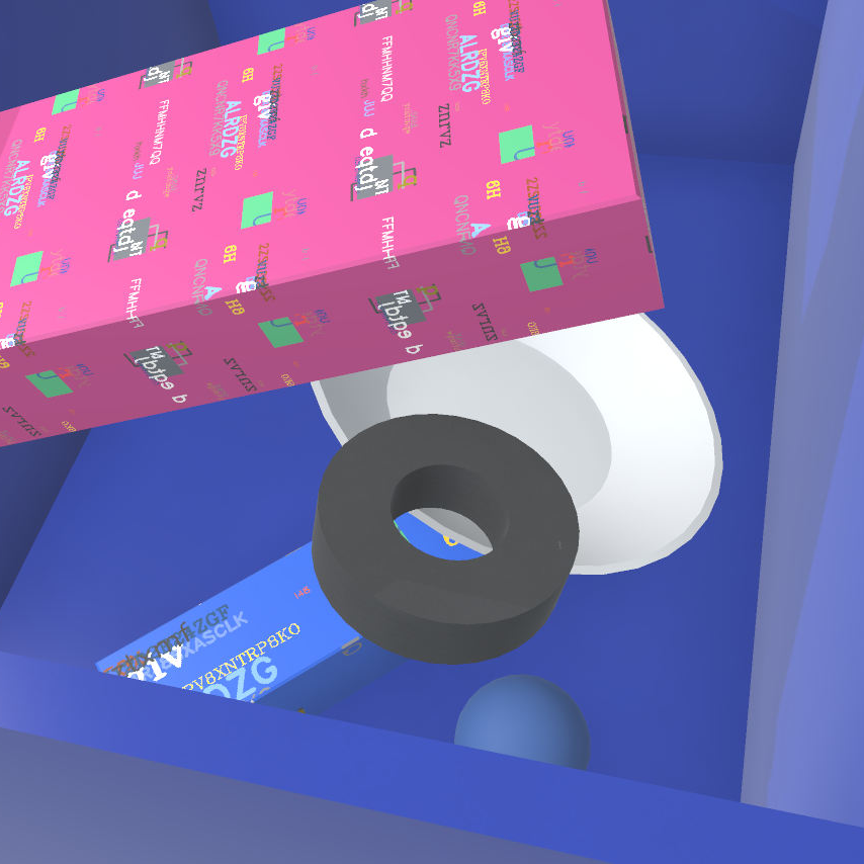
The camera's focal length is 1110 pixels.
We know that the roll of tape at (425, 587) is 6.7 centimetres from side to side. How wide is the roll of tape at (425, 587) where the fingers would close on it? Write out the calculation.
Actual span ≈ 6.7 cm, as given
There's nothing to calculate: the width is 6.7 cm.
